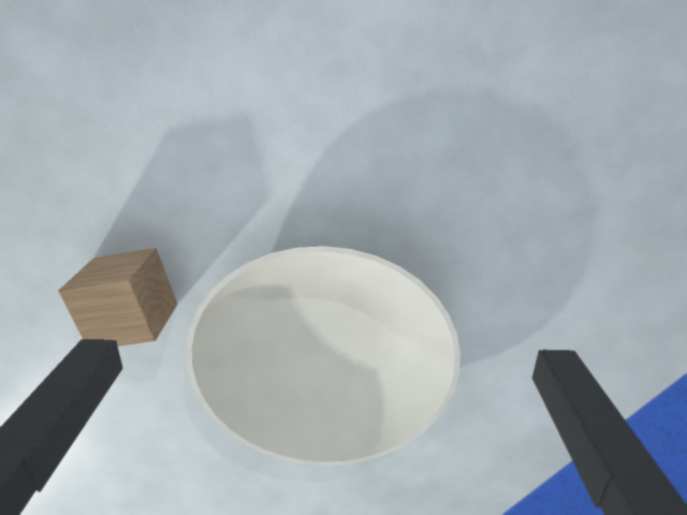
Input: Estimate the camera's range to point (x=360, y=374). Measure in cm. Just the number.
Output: 30.6
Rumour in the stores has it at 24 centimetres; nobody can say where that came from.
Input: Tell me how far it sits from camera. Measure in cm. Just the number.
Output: 30.6
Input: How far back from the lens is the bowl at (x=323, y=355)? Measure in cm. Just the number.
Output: 29.9
